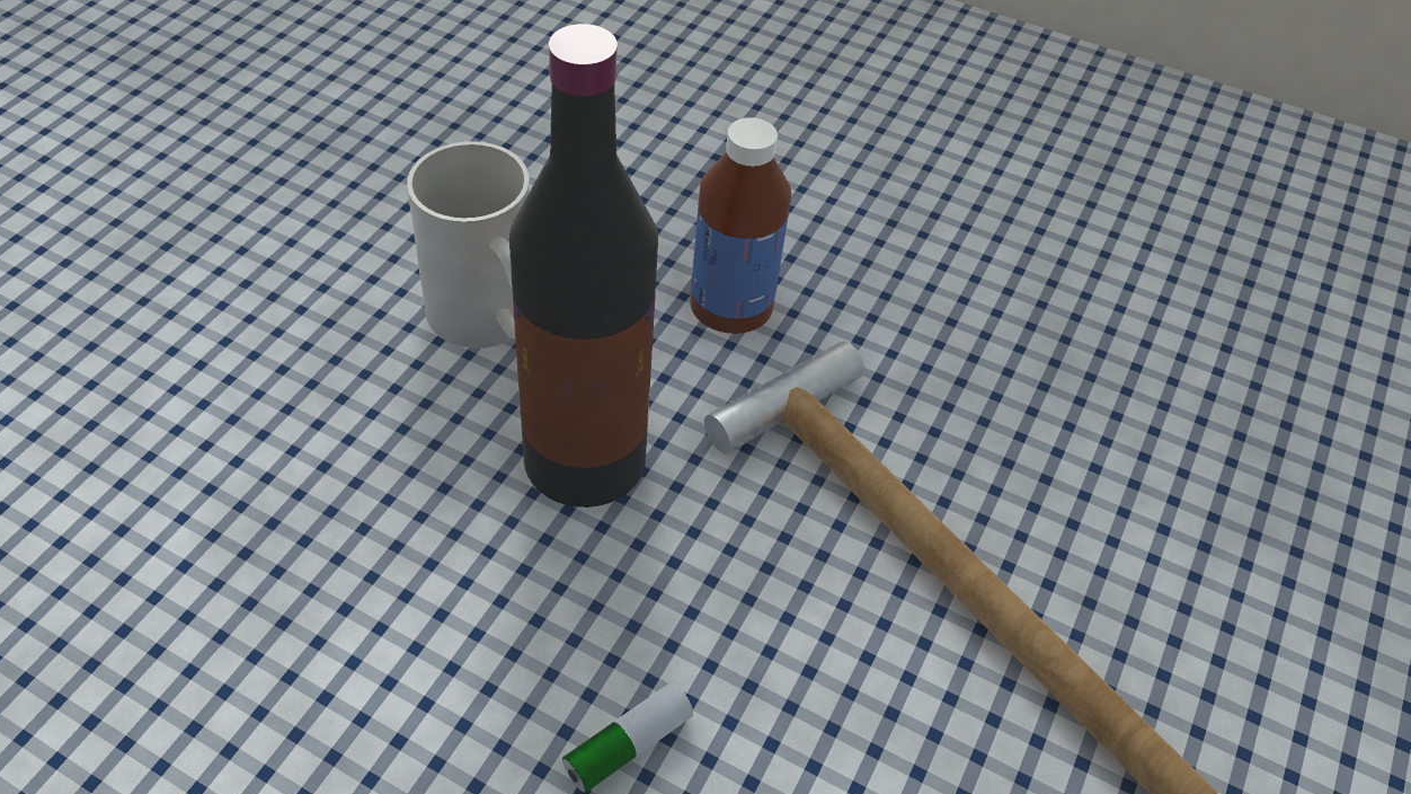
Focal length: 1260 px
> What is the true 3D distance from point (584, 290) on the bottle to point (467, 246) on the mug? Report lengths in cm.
17.4
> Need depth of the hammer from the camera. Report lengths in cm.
70.7
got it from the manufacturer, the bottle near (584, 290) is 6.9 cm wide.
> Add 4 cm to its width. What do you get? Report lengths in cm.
10.9
